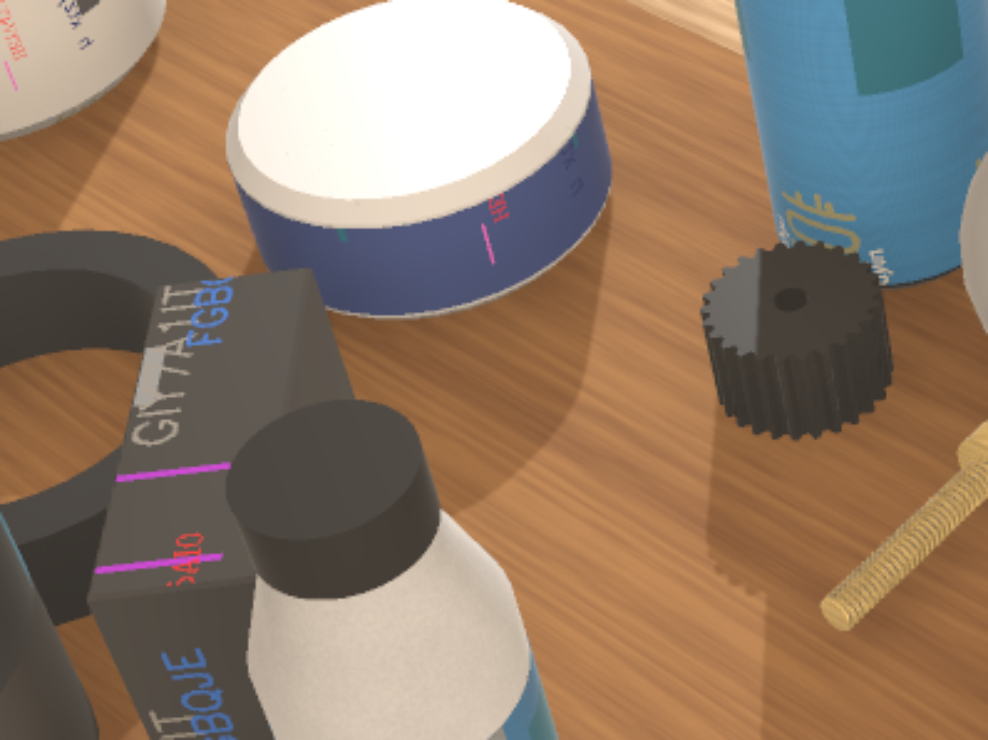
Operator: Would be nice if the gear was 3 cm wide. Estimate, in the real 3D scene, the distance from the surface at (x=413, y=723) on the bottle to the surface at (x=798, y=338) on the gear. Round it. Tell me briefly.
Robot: 17 cm or so.
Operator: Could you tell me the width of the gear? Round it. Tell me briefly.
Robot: Probably around 4 cm.
